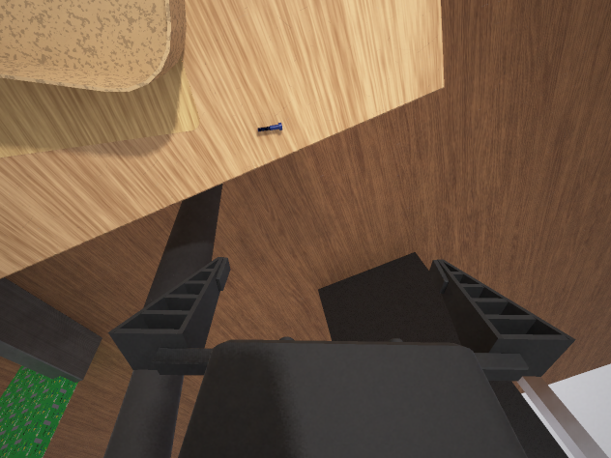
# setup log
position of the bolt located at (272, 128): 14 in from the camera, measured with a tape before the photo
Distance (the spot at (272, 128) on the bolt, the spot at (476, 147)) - 60.6 in
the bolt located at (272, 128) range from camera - 14 in
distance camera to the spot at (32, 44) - 10.8 in
